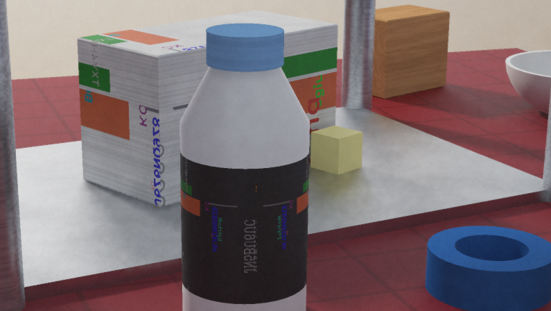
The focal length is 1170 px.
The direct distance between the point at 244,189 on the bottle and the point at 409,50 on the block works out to 17.1 inches.
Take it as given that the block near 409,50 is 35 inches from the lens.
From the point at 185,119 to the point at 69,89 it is 17.8 inches.
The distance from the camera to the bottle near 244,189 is 18.1 inches.
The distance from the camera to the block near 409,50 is 35 inches.
